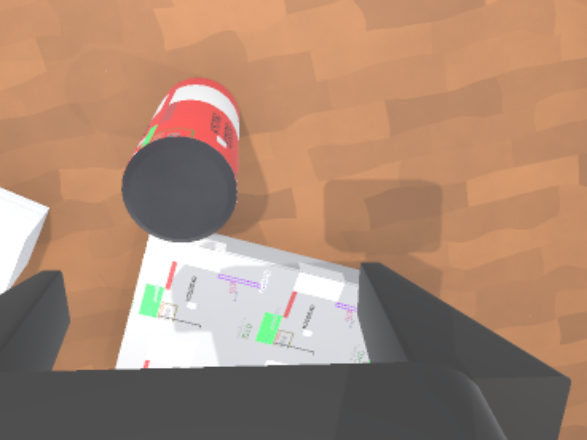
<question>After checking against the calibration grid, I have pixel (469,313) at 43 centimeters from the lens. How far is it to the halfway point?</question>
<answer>That would be 21.5 centimeters.</answer>
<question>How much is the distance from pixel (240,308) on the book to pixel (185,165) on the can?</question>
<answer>It comes to 17.9 centimeters.</answer>
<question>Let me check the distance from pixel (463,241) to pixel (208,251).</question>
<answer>17.8 centimeters</answer>
